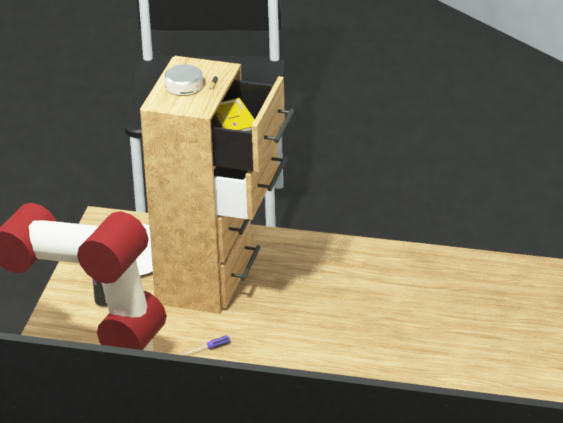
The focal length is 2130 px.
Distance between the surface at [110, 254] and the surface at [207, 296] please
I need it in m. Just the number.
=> 0.5
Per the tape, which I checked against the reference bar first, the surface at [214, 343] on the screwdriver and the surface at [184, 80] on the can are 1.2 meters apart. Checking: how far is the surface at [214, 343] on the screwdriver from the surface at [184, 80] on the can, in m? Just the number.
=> 1.2
